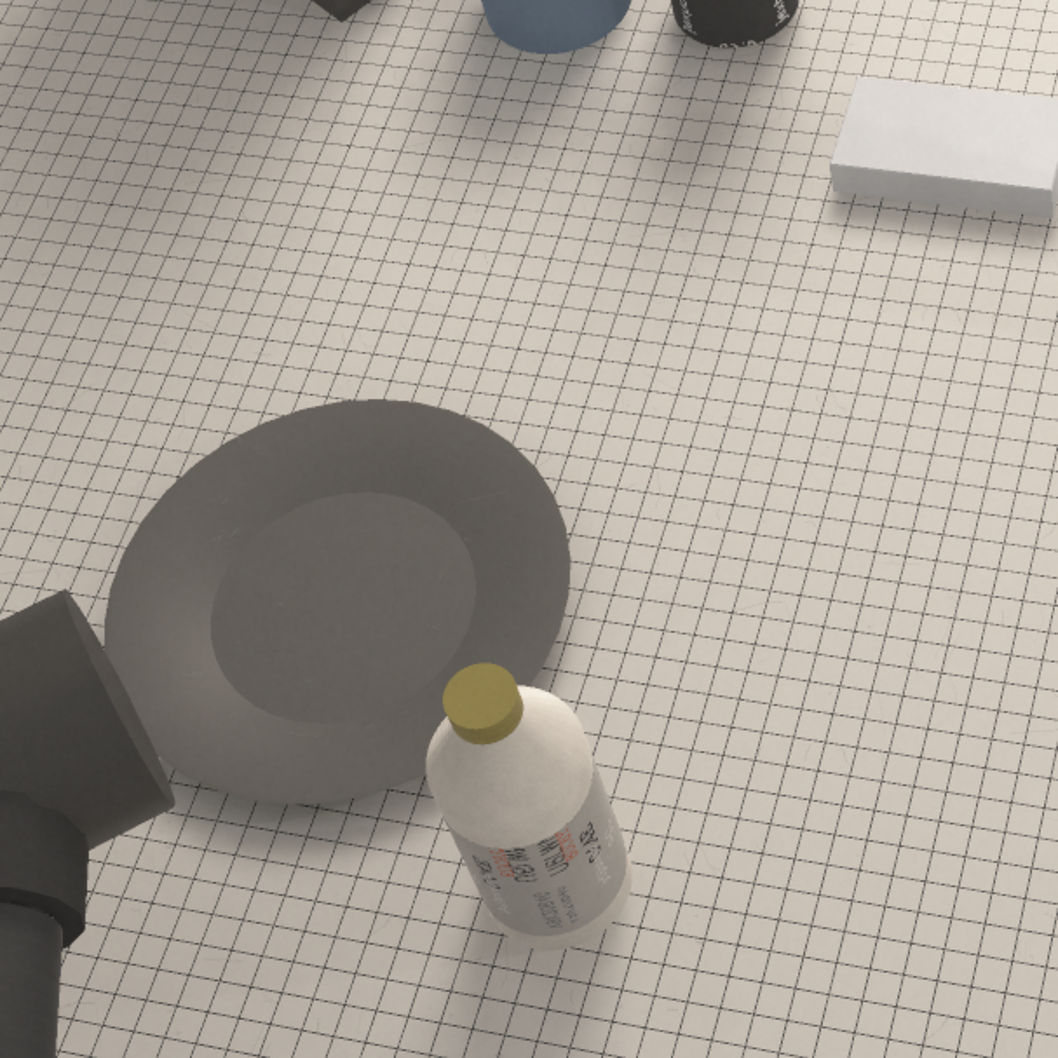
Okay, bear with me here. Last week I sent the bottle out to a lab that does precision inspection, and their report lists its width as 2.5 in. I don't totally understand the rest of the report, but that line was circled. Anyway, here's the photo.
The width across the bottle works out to 2.5 in.
